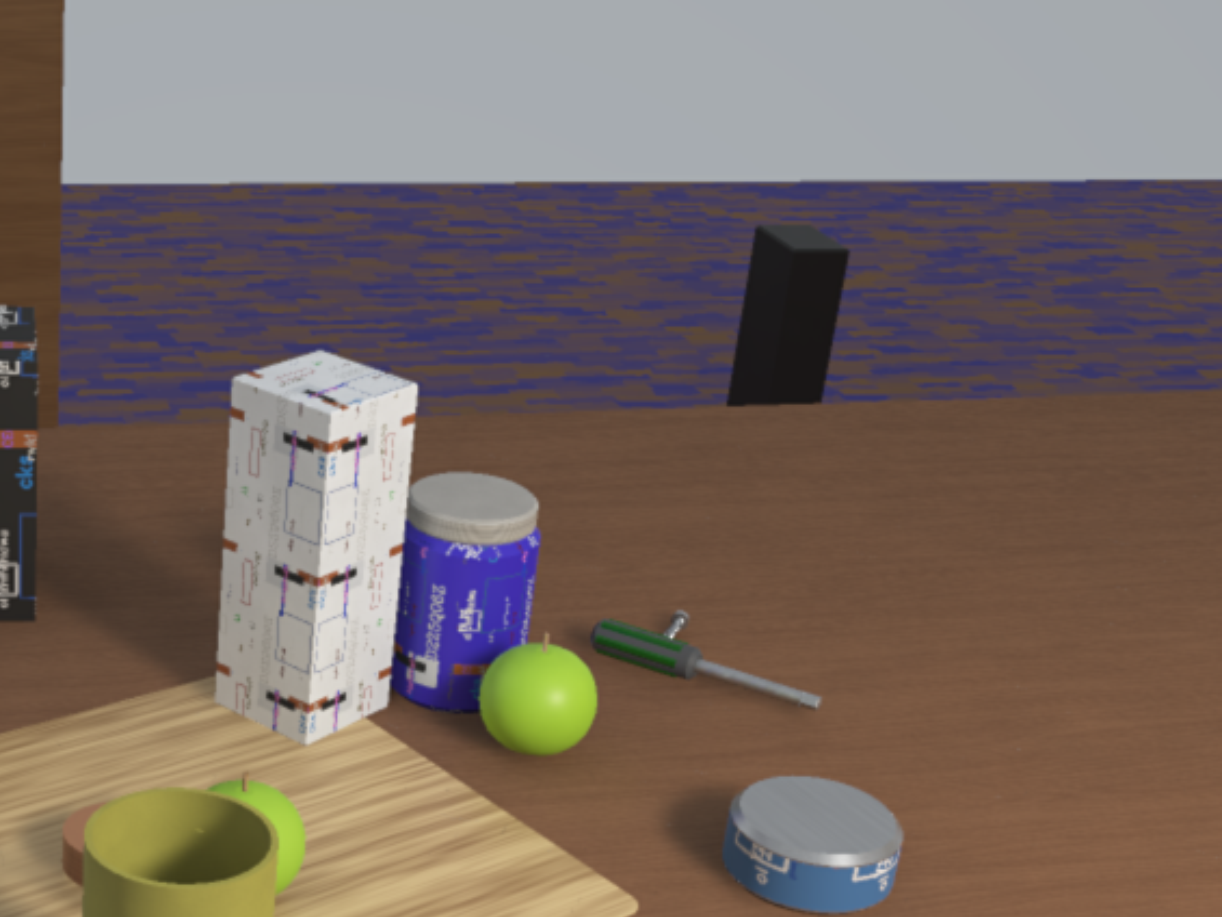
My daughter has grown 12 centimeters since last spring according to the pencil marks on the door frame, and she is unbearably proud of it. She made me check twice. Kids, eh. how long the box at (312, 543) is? 20.8 centimeters.
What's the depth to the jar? 121.6 centimeters.
